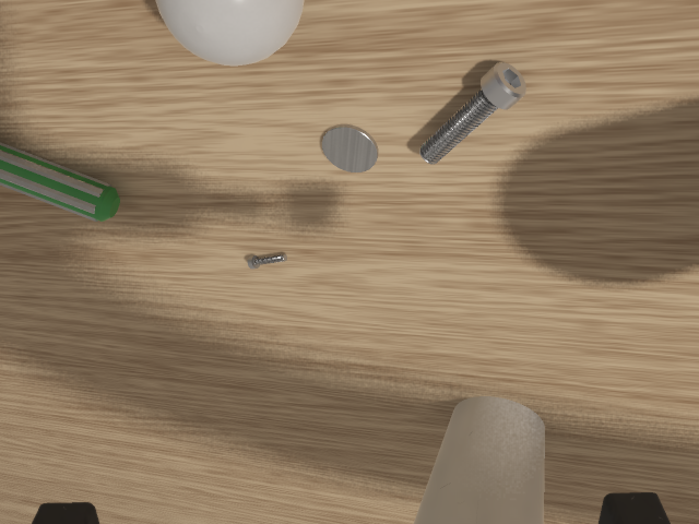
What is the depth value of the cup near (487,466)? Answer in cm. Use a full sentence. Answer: Measured from the camera, the cup near (487,466) is 32.1 cm away.
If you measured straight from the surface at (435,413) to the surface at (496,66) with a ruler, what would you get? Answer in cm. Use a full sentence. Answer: Going straight from the surface at (435,413) to the surface at (496,66) covers 21.4 cm.
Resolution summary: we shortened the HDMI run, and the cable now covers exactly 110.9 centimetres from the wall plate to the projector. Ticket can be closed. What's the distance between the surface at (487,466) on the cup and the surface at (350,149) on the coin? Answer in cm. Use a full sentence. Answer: The Euclidean distance from the surface at (487,466) on the cup to the surface at (350,149) on the coin measures 15.8 cm.
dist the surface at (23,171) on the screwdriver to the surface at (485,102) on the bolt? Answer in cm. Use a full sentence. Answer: From the surface at (23,171) on the screwdriver to the surface at (485,102) on the bolt it is 19.3 cm.
